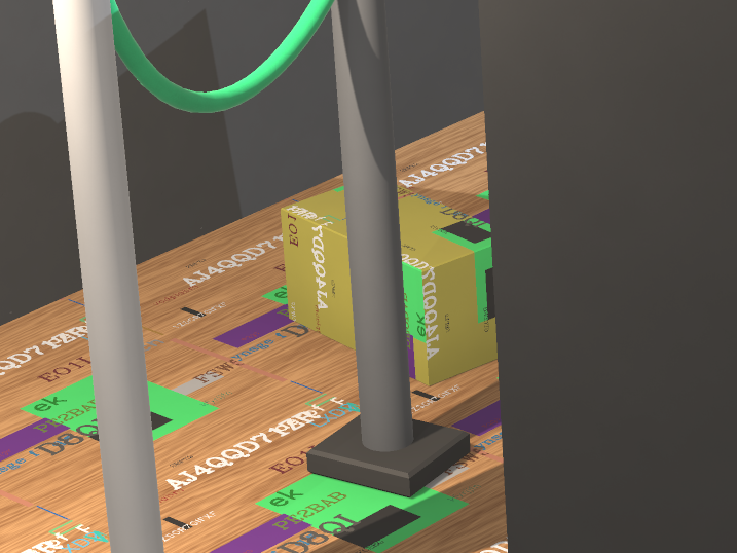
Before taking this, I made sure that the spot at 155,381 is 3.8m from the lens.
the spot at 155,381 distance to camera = 3.8m
